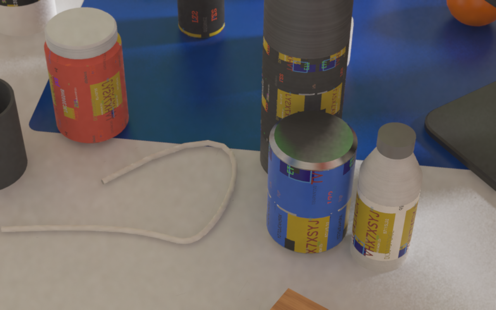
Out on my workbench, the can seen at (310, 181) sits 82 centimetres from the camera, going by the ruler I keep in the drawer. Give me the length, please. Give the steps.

Distance from the camera = 82.0 cm, as given
Edges: (309, 253), (314, 110)
Apparent size = sqrt((314 - 309)**2 + (253 - 110)**2) = 143 px
Focal length ~ 950 px
True size = distance from the camera * apparent size / focal length = 82.0 * 143 / 950 = 12.3 cm
